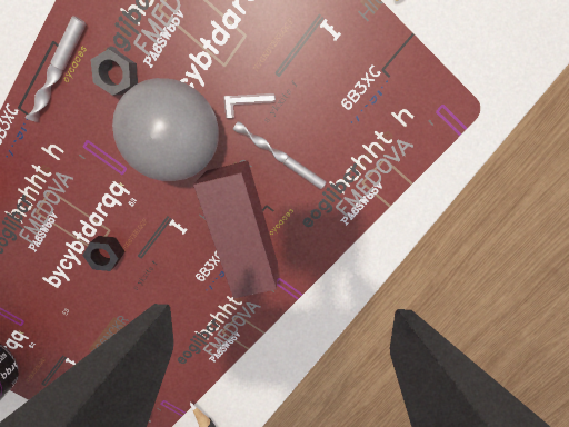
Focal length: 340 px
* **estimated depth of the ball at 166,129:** 199 mm
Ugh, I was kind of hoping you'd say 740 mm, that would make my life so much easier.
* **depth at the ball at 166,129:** 199 mm
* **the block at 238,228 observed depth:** 247 mm
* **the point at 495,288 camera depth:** 1141 mm
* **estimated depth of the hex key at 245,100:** 250 mm
